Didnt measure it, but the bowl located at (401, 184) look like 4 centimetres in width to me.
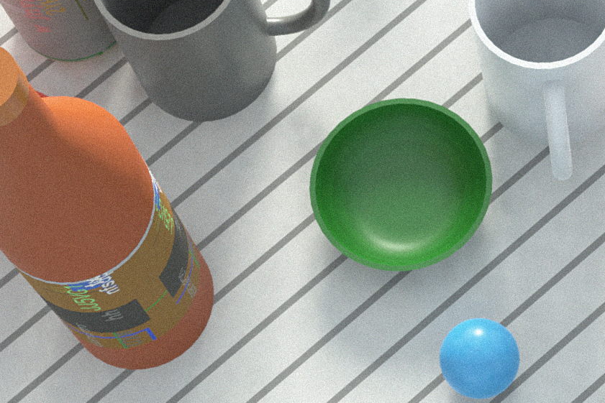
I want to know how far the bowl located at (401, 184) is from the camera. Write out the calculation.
Real size ≈ 9.3 cm
Edge pixels: (313, 213), (487, 155)
Size in the image = √((487 − 313)² + (213 − 155)²) = 183 px
Focal length ≈ 2360 px
Depth = focal length × real size / size in the image = 2360 × 9.3 / 183 = 119.9 cm
